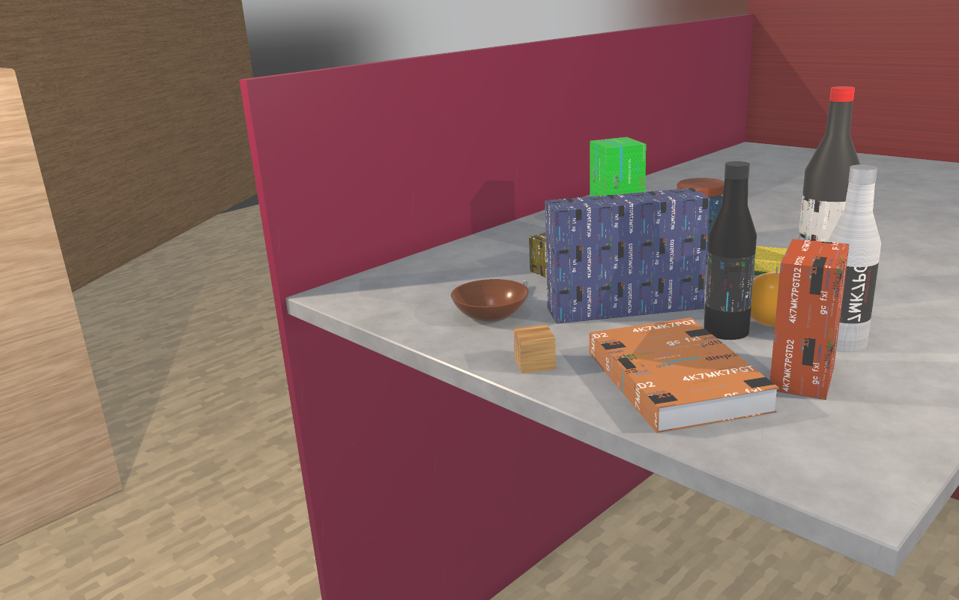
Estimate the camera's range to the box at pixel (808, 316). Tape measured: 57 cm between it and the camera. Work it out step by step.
Depth ≈ 57.0 cm (your figure)
No estimate is needed, so the answer is 57.0 cm.
